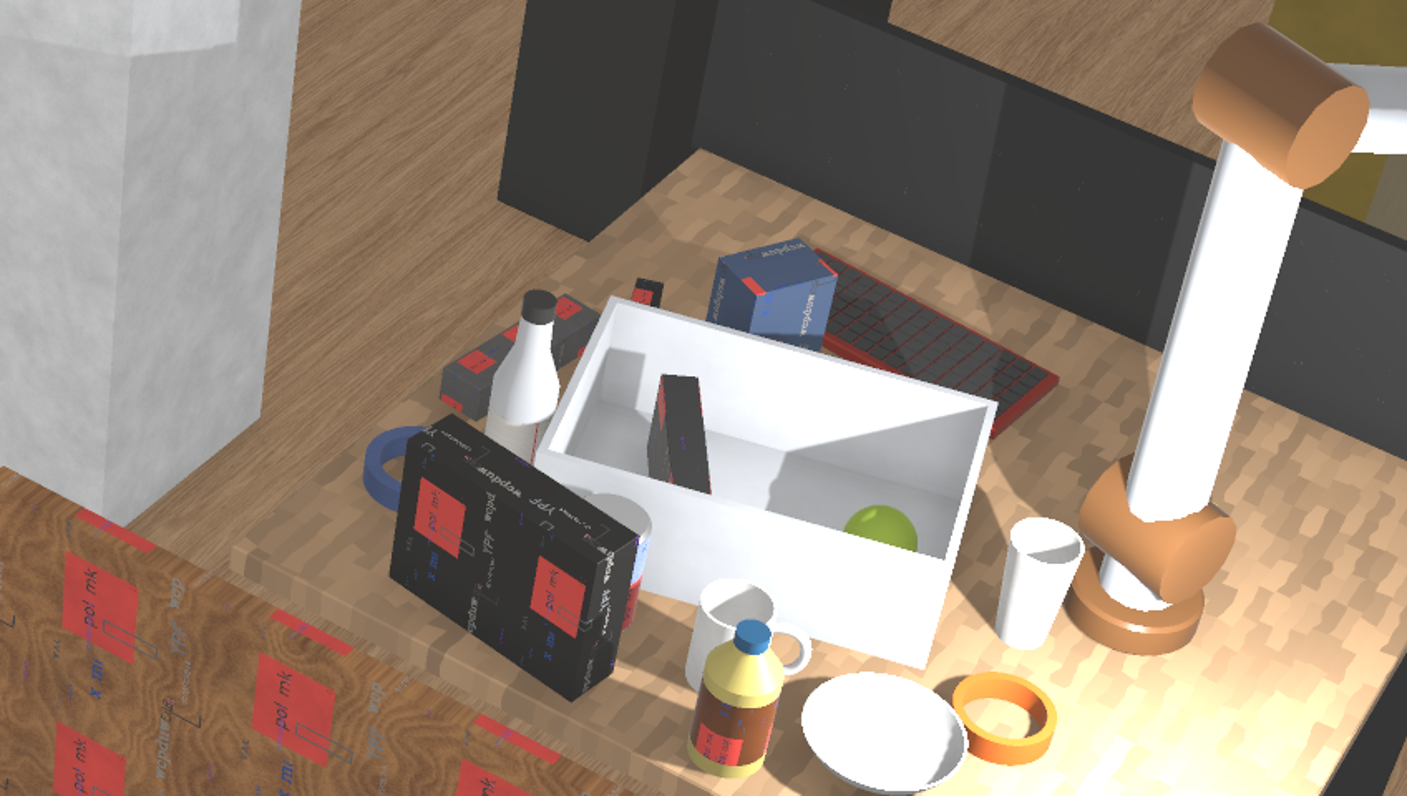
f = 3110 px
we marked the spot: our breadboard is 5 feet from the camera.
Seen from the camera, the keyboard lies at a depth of 10 feet.
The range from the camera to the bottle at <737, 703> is 8 feet.
